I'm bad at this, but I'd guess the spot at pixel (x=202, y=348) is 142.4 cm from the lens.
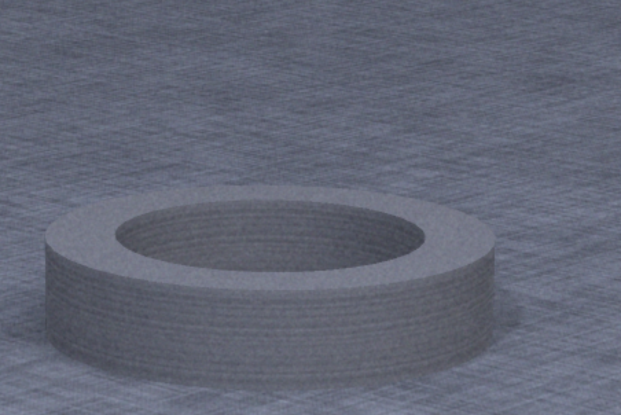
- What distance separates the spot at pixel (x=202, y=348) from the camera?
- approx. 84.4 cm
